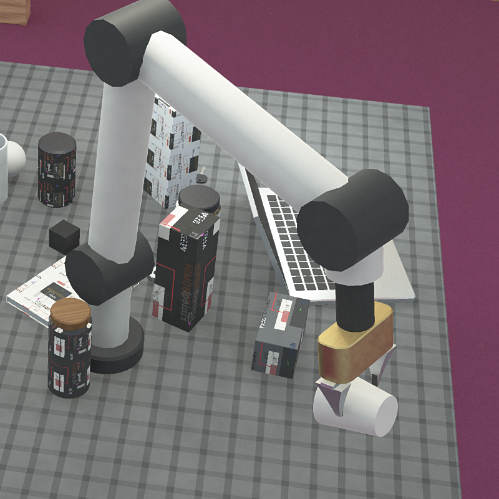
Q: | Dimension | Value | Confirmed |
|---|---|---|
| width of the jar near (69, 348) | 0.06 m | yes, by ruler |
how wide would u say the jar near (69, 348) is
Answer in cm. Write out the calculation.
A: Physical span = 6.0 cm, as given
So the width is 6.0 cm.
